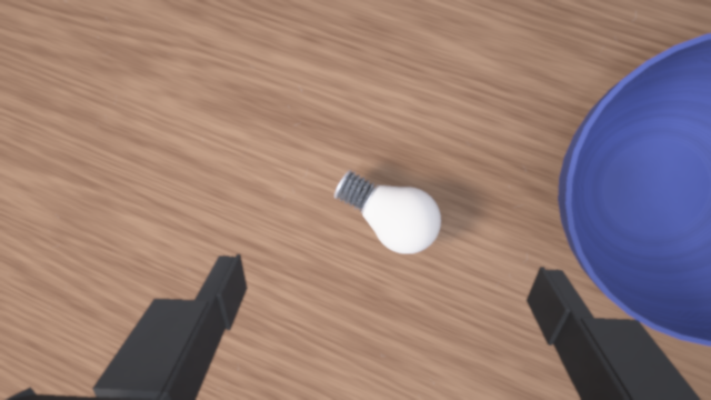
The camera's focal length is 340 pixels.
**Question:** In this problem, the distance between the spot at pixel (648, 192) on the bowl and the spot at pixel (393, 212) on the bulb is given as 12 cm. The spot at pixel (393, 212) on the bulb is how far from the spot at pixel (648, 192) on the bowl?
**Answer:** 12 cm

